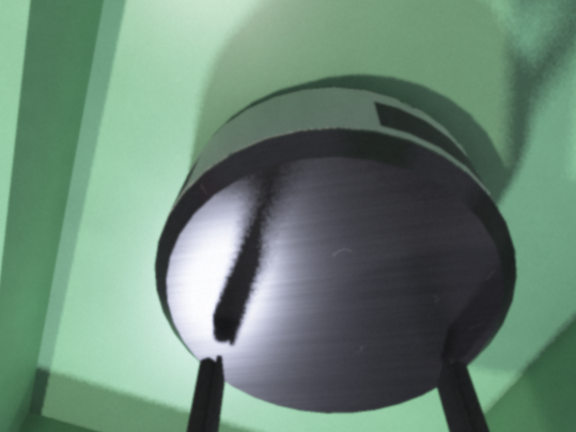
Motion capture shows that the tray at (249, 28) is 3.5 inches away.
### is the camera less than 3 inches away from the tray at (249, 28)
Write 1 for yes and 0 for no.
0

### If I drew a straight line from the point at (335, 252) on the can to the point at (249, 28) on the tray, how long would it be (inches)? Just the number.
1.7

